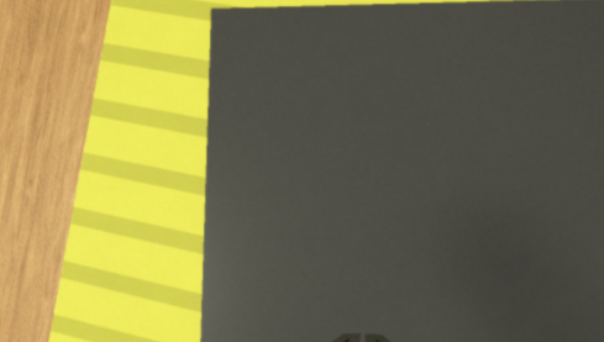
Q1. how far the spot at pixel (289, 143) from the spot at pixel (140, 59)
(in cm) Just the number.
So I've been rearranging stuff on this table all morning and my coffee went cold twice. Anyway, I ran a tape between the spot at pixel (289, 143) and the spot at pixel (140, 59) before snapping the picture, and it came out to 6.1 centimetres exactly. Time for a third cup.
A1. 6.1

